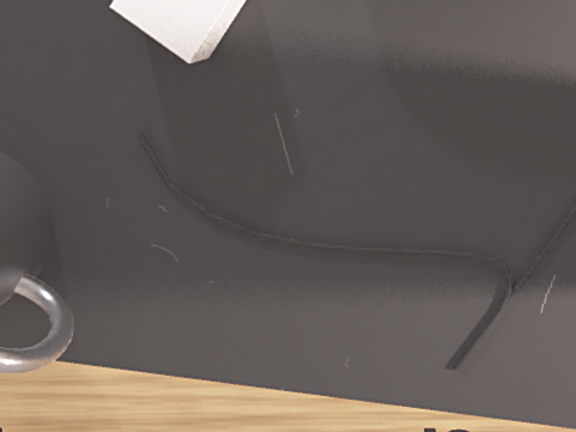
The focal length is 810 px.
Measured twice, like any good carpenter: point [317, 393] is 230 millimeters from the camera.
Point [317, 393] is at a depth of 230 millimeters.
